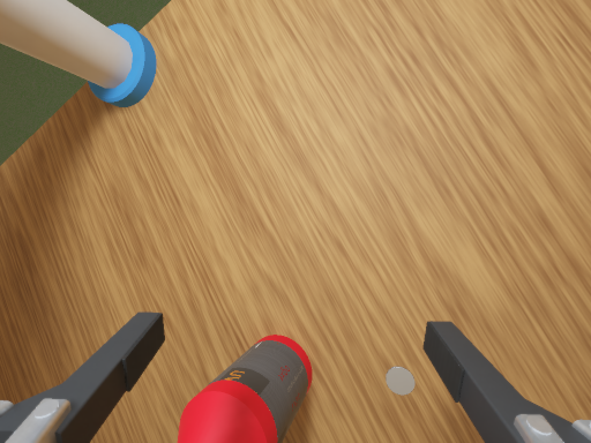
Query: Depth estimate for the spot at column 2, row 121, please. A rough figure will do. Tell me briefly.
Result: The camera is 161 cm from the spot at column 2, row 121.
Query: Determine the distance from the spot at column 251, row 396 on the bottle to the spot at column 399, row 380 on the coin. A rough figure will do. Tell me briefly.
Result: Estimated: 14 cm.
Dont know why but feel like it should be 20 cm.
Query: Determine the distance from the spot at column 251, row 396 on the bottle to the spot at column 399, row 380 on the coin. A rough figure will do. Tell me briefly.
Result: Looks like 14 cm.
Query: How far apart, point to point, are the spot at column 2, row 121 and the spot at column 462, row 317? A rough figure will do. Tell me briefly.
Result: Somewhere around 228 cm.
